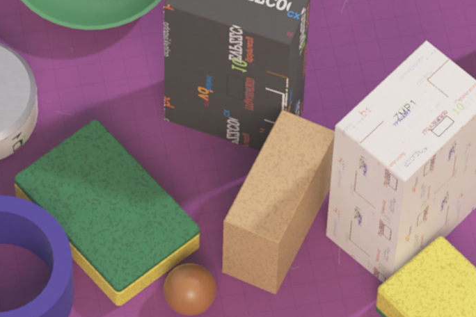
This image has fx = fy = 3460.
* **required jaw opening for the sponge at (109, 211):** 8 cm
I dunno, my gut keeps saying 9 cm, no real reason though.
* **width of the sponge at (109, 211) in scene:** 8 cm
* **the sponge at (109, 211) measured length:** 12 cm
